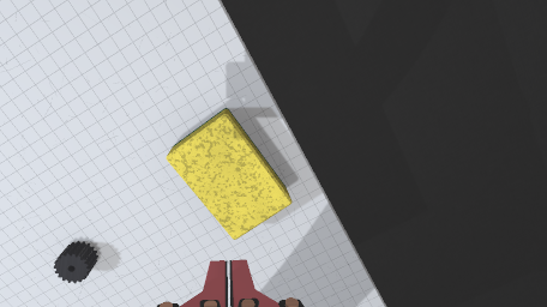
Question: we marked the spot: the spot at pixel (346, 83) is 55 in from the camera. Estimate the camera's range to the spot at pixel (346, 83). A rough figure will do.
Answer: 55 in.

